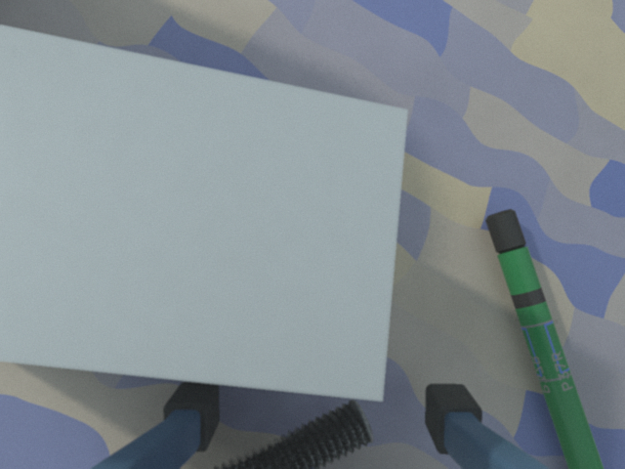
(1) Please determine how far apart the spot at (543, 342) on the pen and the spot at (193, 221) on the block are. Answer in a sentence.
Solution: The direct distance between the spot at (543, 342) on the pen and the spot at (193, 221) on the block works out to 4.7in.
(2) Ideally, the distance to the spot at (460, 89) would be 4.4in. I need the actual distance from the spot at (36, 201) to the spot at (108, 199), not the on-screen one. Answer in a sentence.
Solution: The distance from the spot at (36, 201) to the spot at (108, 199) is 0.4in.
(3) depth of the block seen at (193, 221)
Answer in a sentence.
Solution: Along the camera's viewing axis, the block seen at (193, 221) is 3in out.
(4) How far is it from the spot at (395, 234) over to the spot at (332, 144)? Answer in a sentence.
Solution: From the spot at (395, 234) to the spot at (332, 144) it is 0.7in.
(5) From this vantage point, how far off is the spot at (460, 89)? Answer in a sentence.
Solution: The depth of the spot at (460, 89) is 6.7in.
